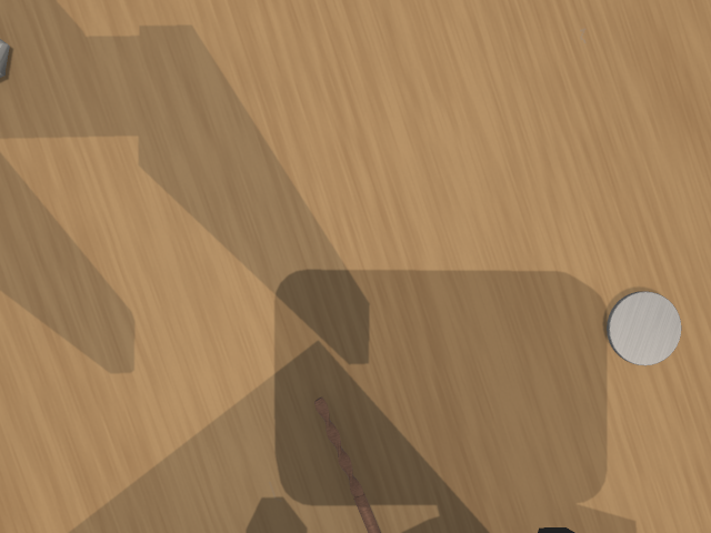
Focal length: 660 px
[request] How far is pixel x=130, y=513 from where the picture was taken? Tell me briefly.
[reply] The z-distance from the camera to pixel x=130, y=513 is 18.8 cm.
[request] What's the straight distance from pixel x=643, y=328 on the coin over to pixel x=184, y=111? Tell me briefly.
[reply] A string stretched from pixel x=643, y=328 on the coin to pixel x=184, y=111 would measure 14.7 cm.
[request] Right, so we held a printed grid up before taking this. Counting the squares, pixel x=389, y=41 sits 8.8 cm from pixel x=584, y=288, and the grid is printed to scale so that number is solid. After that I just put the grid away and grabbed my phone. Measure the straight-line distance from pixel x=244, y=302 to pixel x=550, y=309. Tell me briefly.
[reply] Measured in 3D, the distance from pixel x=244, y=302 to pixel x=550, y=309 is 8.5 cm.
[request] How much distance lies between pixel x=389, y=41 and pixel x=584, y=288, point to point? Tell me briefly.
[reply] The segment joining pixel x=389, y=41 and pixel x=584, y=288 has a length of 8.8 cm.
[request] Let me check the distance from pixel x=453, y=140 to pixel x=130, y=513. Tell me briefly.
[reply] A string stretched from pixel x=453, y=140 to pixel x=130, y=513 would measure 13.6 cm.
